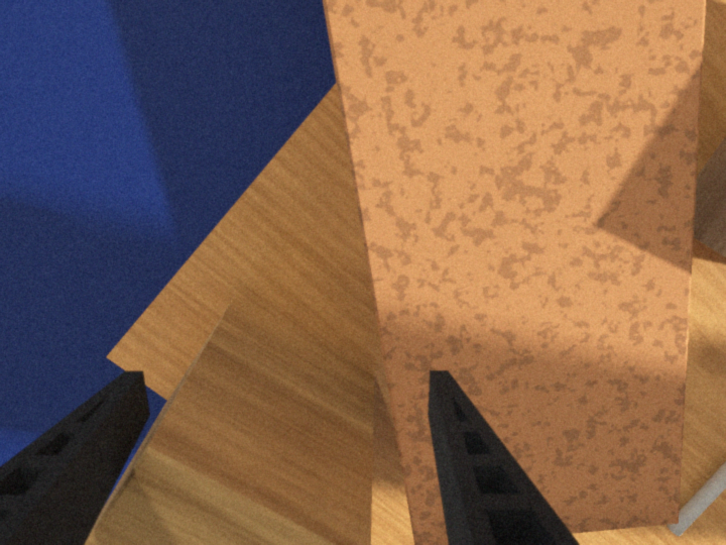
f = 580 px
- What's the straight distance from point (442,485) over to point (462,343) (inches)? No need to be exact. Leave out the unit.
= 2
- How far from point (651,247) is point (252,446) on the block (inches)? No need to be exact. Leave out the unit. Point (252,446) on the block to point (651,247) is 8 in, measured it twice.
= 8
